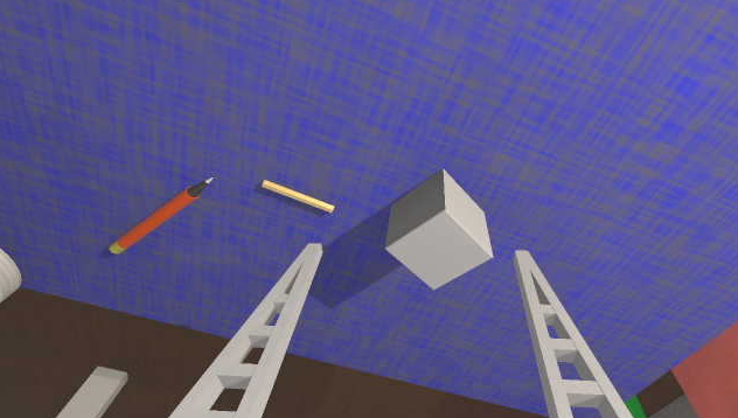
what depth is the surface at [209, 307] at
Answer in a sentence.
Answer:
The depth is 36.5 cm.
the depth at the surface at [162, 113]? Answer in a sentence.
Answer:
The depth is 24.9 cm.
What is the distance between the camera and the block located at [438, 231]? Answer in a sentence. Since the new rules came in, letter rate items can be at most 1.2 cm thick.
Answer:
That's 21.2 cm.
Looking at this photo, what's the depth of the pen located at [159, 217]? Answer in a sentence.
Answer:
I'd estimate 29.1 cm.
